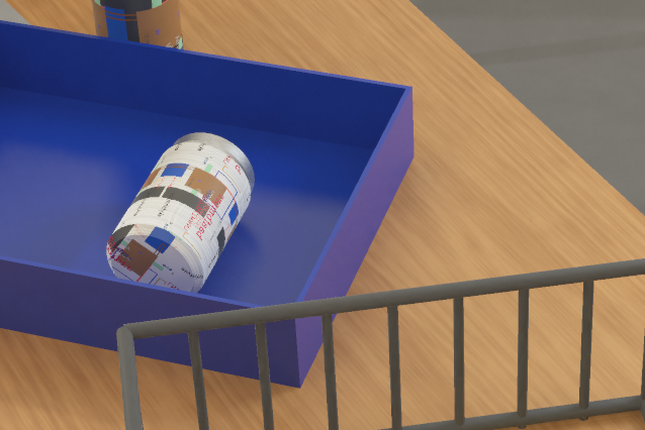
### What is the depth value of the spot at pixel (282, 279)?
1.78m.

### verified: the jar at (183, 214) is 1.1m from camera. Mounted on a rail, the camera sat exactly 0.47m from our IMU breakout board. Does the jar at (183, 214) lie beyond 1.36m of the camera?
No.

